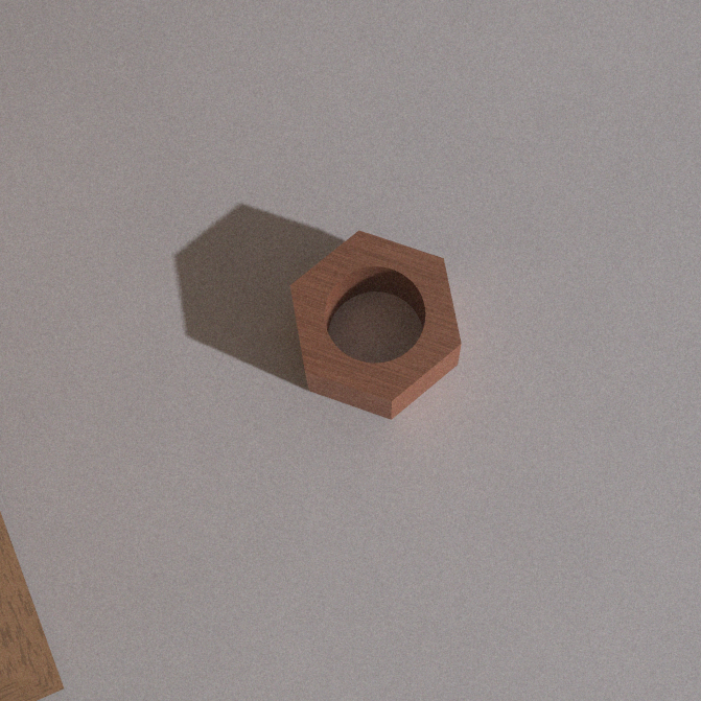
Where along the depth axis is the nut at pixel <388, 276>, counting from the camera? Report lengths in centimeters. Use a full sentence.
Relative to the camera, the nut at pixel <388, 276> sits at a depth of 30.3 cm.
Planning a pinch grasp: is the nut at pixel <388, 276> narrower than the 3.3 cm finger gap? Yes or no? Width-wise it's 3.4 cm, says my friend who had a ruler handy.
no
